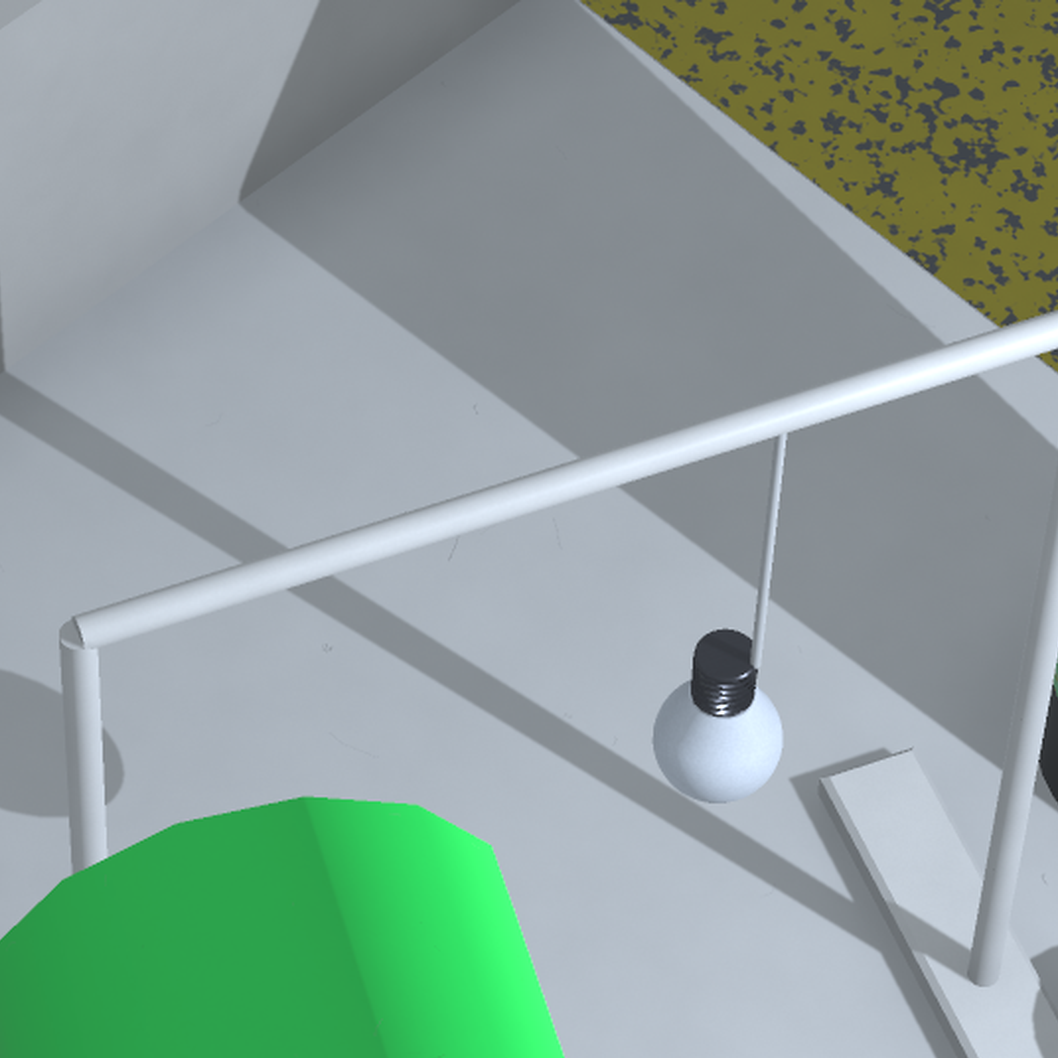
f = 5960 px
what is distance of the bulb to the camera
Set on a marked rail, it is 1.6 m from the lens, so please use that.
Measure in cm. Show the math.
Distance from the camera = 160.0 cm (from the question)
So the depth is 160.0 cm.
